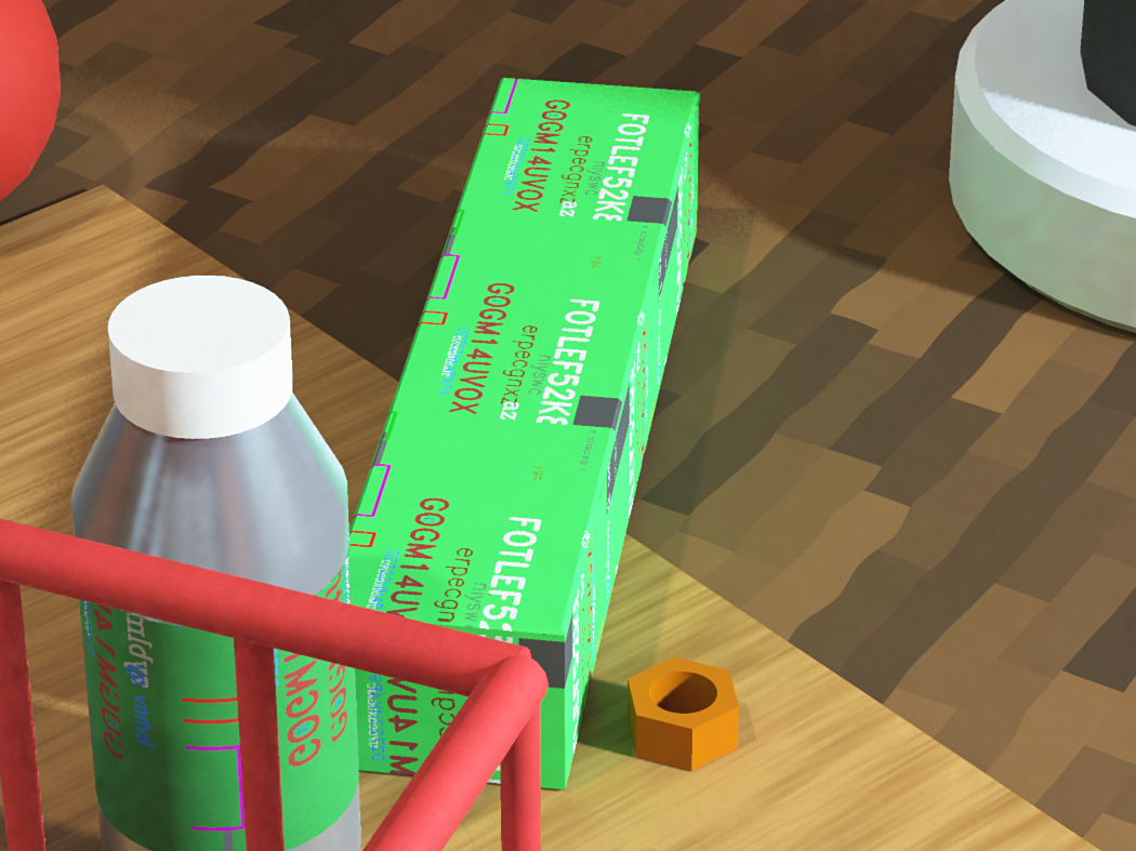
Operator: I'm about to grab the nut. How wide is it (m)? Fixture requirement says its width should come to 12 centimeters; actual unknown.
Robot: 0.02
